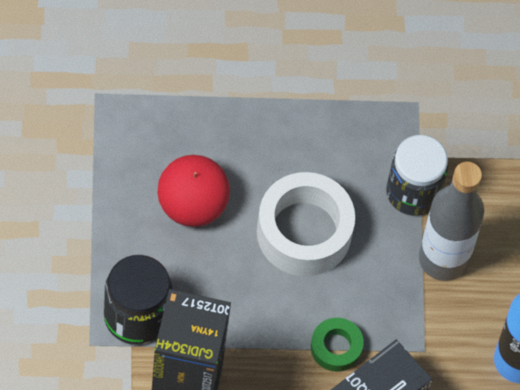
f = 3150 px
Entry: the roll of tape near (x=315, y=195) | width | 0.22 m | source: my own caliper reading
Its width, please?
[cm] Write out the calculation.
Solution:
Real size = 22.0 cm (from the question)
There's nothing to calculate: the width is 22.0 cm.
